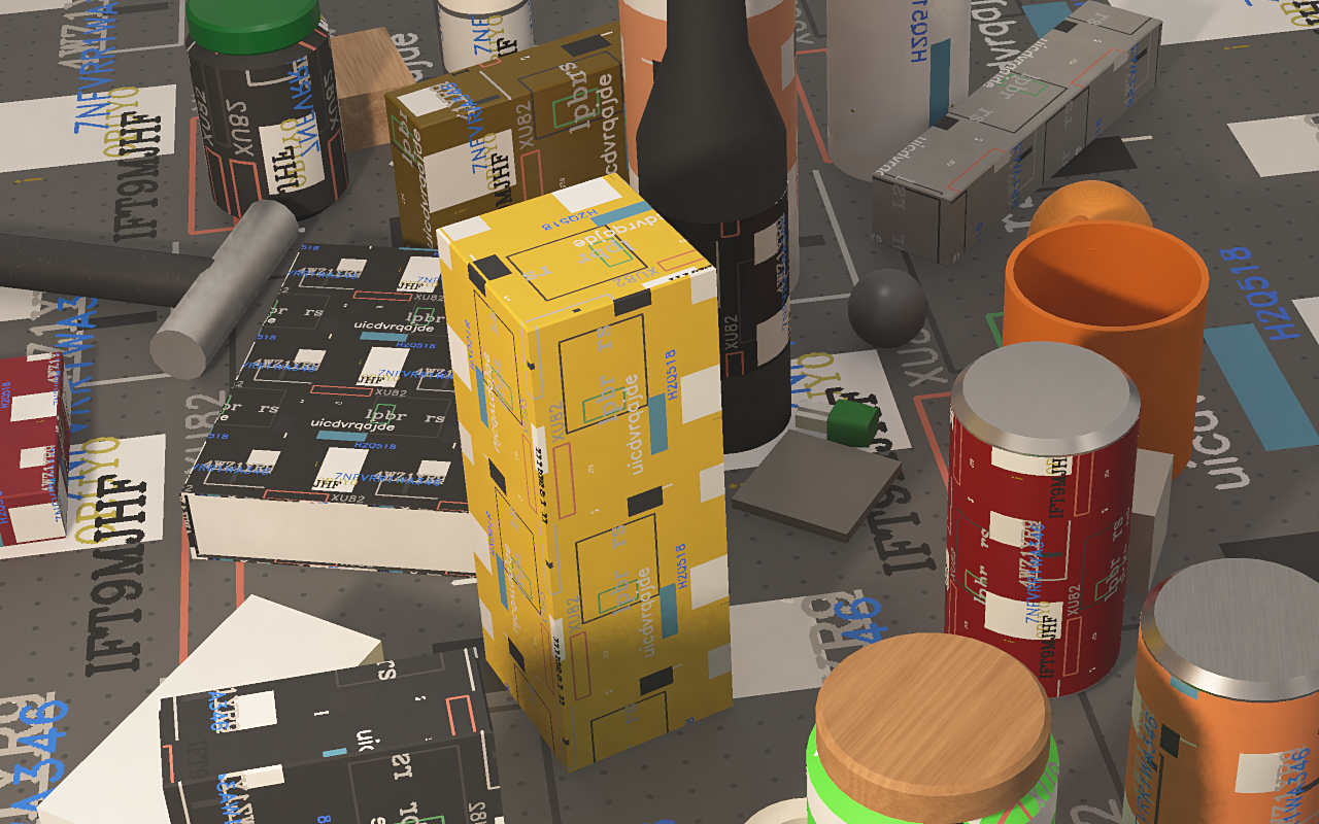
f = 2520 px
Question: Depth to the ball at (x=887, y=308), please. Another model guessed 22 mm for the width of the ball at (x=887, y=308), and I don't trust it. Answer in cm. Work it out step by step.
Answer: Physical size ≈ 3.4 cm
Edges: (848, 308), (926, 308)
Size in the image = 926 − 848 = 78 px
Distance from the camera = focal length × physical size ÷ size in the image = 2520 × 3.4 ÷ 78 = 109.8 cm
